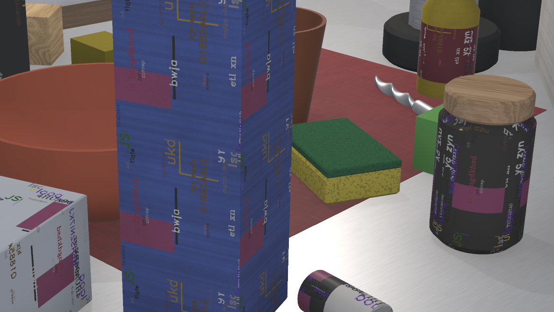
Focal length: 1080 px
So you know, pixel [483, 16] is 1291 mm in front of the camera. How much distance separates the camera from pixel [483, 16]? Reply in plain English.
The distance between the lens and pixel [483, 16] is 1291 mm.
